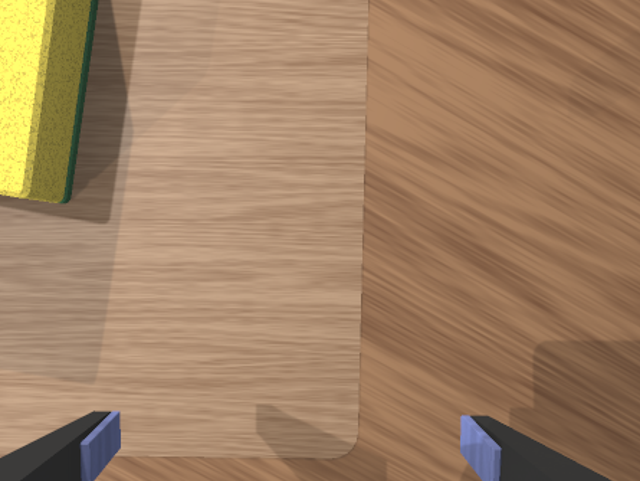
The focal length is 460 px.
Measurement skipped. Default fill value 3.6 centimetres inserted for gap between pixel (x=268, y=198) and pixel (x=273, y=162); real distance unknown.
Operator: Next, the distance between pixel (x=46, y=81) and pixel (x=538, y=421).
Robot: 26.3 centimetres
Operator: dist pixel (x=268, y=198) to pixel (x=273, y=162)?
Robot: 1.7 centimetres
